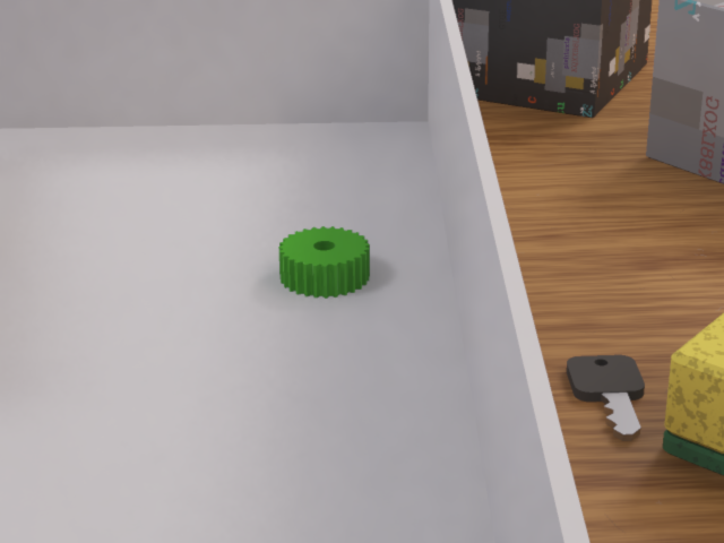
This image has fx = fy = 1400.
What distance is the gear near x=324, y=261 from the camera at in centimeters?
The camera is 45.7cm from the gear near x=324, y=261.
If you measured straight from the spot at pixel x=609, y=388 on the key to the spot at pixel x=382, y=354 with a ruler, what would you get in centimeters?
Around 6.9cm, point to point.
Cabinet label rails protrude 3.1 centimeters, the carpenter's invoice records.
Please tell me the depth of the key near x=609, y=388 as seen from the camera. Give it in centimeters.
Its depth is about 40.7cm.
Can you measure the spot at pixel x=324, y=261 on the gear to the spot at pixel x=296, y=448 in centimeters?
Around 9.1cm.
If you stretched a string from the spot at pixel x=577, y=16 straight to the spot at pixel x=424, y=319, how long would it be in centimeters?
I get 20.5cm.
